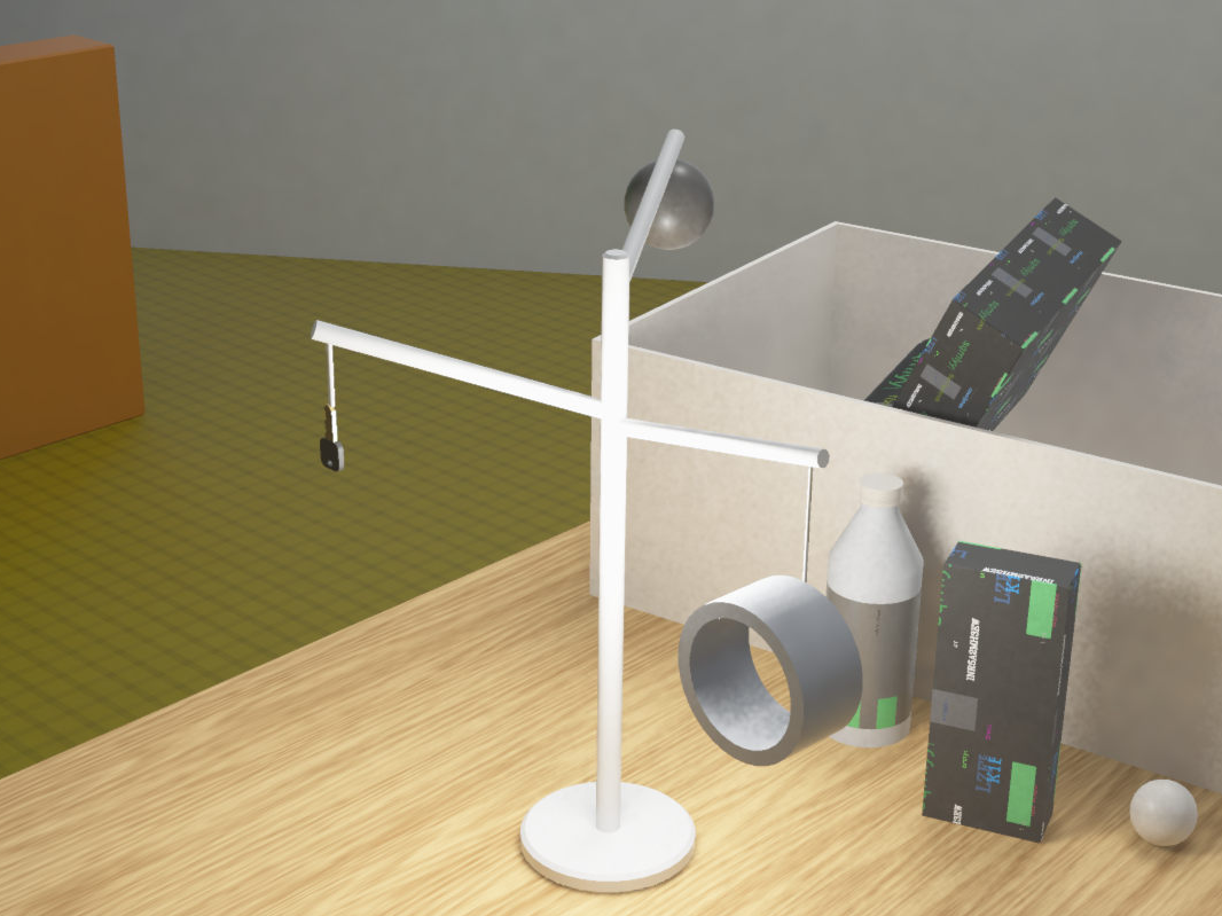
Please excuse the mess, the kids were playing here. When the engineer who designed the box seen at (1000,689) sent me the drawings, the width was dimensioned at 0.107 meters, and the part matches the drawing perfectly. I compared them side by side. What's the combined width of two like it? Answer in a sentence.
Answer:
Going by the figure you gave, it's 0.214 meters.
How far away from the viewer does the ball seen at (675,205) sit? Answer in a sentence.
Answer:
The distance from the camera to the ball seen at (675,205) is 1.546 meters.
